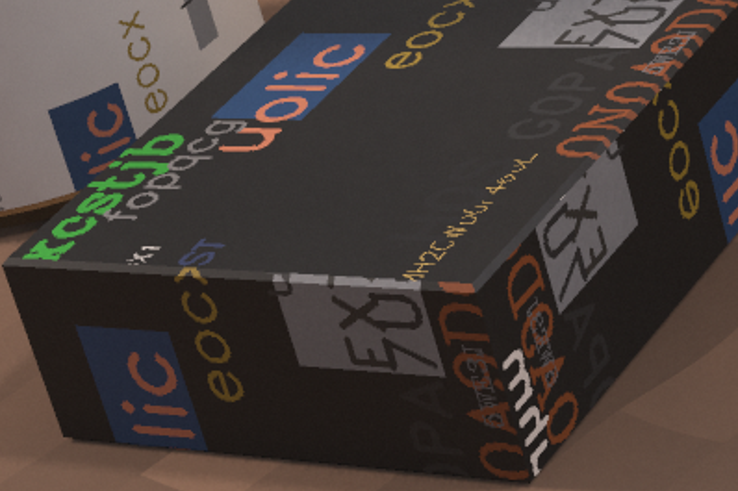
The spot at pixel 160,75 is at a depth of 522 millimeters.
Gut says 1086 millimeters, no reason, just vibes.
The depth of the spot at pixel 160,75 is 522 millimeters.
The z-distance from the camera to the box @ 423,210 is 432 millimeters.
